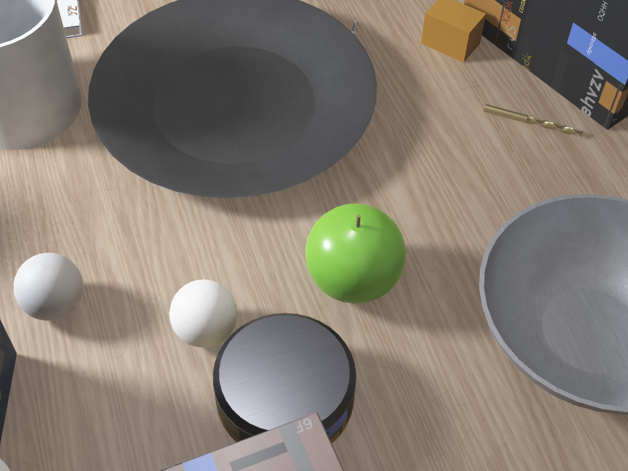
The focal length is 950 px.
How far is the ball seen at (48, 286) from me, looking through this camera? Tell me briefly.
Relative to the camera, the ball seen at (48, 286) sits at a depth of 586 mm.
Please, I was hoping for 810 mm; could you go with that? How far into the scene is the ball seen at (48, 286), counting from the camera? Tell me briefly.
The z-distance from the camera to the ball seen at (48, 286) is 586 mm.
